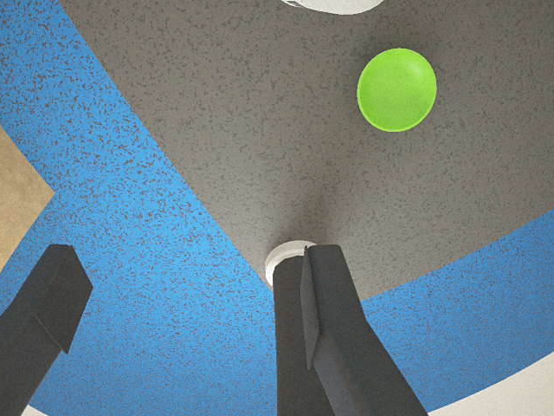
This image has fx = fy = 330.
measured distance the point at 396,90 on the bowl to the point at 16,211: 1.253 m
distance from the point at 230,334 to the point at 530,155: 1.758 m
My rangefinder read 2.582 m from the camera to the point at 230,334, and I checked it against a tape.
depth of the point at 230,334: 2.582 m
